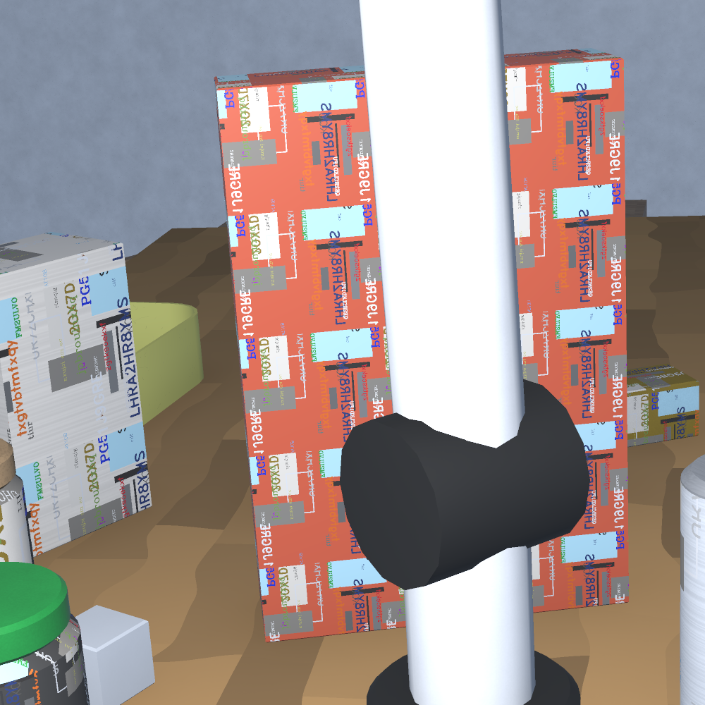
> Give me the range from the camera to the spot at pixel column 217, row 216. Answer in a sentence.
The range from the camera to the spot at pixel column 217, row 216 is 146.5 inches.
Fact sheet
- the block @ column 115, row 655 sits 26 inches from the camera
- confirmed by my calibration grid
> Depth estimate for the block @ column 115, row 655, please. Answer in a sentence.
Seen from the camera, the block @ column 115, row 655 lies at a depth of 26 inches.
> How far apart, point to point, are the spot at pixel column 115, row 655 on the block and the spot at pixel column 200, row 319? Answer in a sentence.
Going straight from the spot at pixel column 115, row 655 on the block to the spot at pixel column 200, row 319 covers 25.9 inches.
